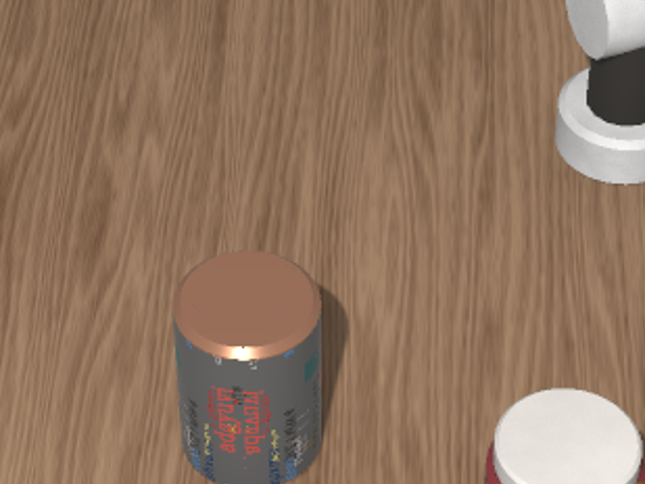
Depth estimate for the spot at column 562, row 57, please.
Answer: The camera is 144.7 cm from the spot at column 562, row 57.
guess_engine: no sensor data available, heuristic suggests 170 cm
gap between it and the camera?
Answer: 144.7 cm from the camera.
